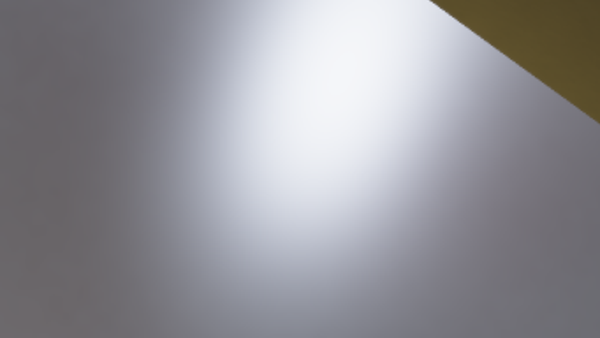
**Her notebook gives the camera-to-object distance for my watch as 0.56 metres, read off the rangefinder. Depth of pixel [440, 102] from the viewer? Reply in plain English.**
Estimated at 0.363 metres.

